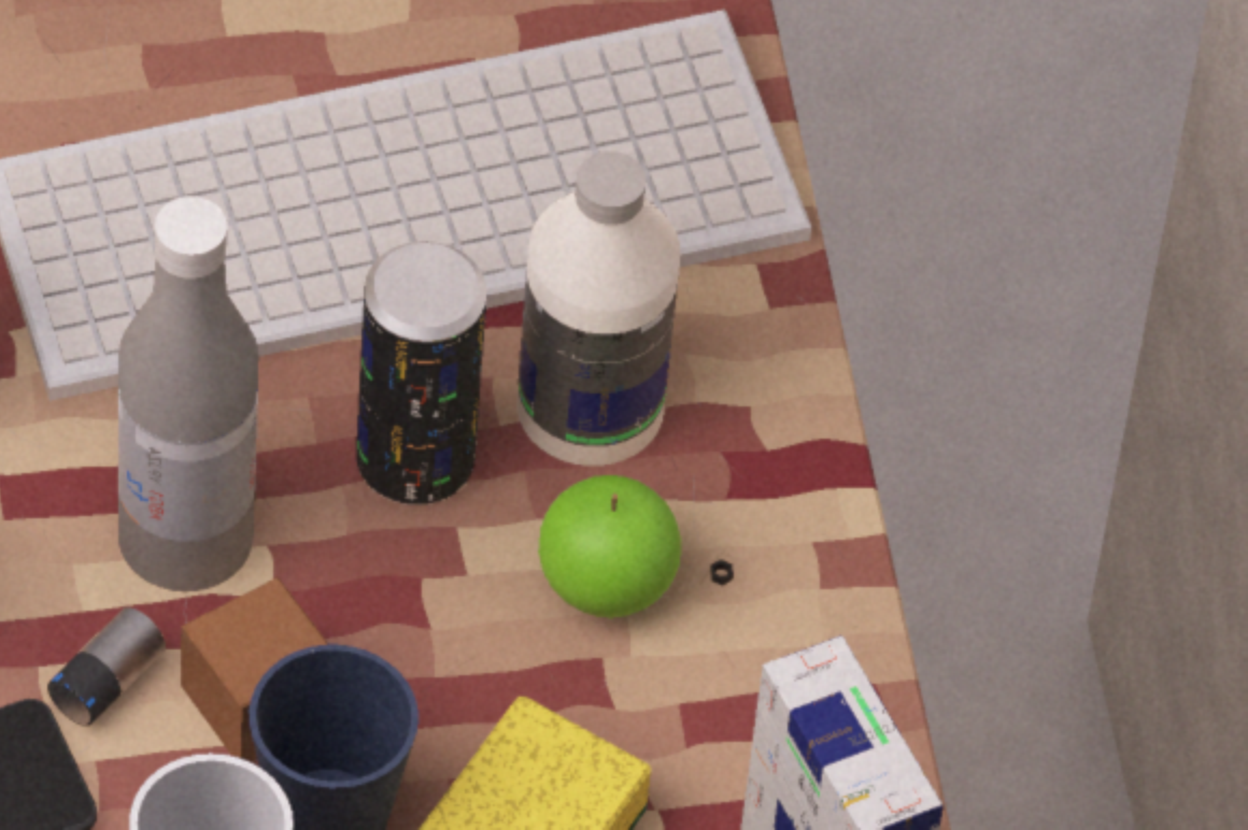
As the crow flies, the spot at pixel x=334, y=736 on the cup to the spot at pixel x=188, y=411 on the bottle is 0.16 m.
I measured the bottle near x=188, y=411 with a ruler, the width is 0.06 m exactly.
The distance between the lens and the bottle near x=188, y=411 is 3.16 m.
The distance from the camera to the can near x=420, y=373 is 3.21 m.
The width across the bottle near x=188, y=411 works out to 0.06 m.
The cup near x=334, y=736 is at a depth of 3.19 m.
